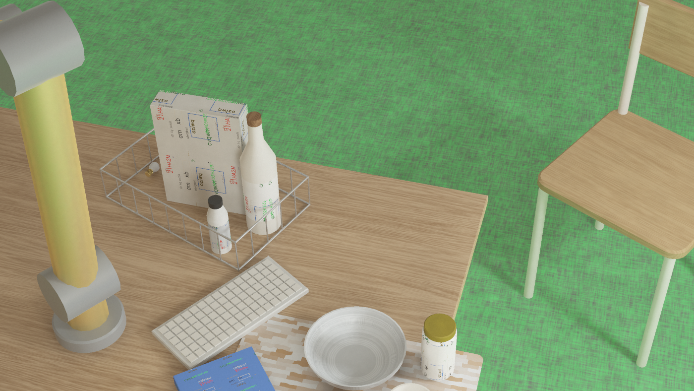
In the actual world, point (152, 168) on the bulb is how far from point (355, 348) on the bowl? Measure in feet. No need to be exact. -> 2
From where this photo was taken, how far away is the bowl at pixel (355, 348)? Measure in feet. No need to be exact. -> 7
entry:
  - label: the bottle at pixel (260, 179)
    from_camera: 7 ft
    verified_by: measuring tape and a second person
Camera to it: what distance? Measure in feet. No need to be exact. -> 7
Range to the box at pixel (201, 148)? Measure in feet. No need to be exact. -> 7
